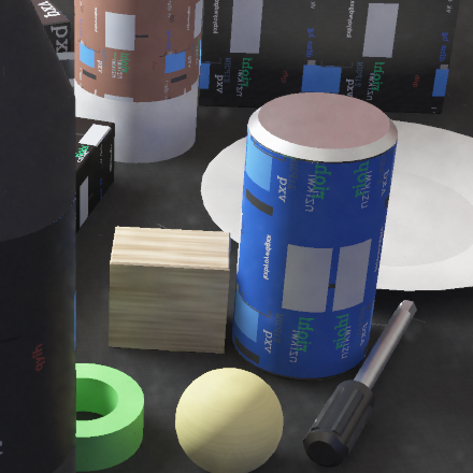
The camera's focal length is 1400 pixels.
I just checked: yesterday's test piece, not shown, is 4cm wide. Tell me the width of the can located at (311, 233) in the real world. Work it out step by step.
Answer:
Distance from the camera ≈ 63.4 cm
Edges: (240, 231), (382, 242)
Size in pixels = √((382 - 240)² + (242 - 231)²) = 142 px
Physical size = distance from the camera · size in pixels / focal length = 63.4 · 142 / 1400 = 6.4 cm
